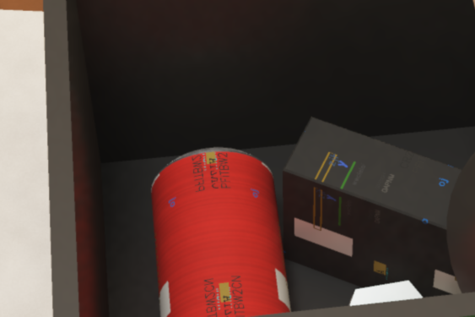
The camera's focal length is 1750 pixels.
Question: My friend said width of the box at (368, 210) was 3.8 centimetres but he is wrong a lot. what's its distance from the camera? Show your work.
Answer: Physical size ≈ 7.2 cm
Edges: (282, 183), (446, 240)
Size in the image = sqrt((446 - 282)^2 + (240 - 183)^2) = 174 px
Distance = focal length * physical size / size in the image = 1750 * 7.2 / 174 = 72.4 cm
